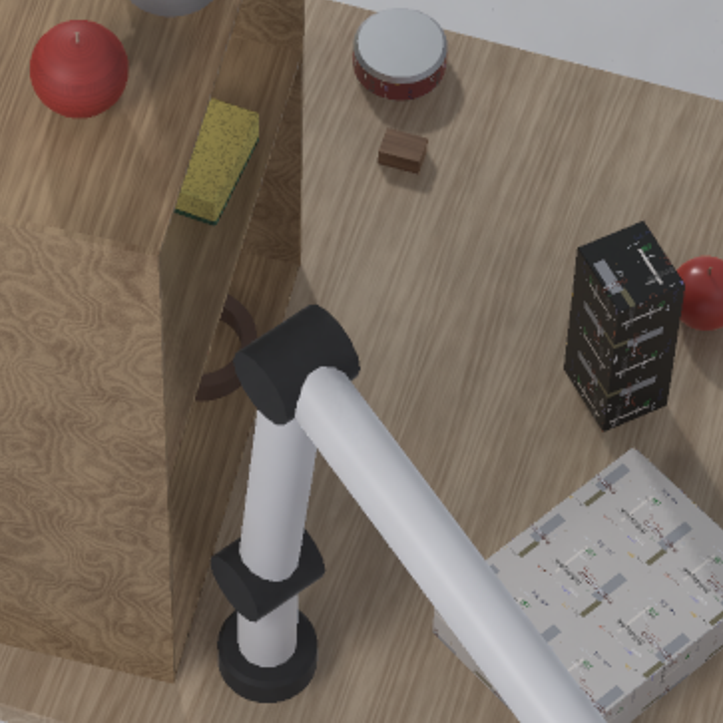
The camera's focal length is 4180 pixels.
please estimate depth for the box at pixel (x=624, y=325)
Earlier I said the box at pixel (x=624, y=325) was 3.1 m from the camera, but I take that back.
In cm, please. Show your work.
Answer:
Actual size ≈ 9.2 cm
Edge pixels: (571, 320), (675, 332)
Apparent size = √((675 - 571)² + (332 - 320)²) = 105 px
Distance from the camera = focal length · actual size / apparent size = 4180 · 9.2 / 105 = 366.2 cm
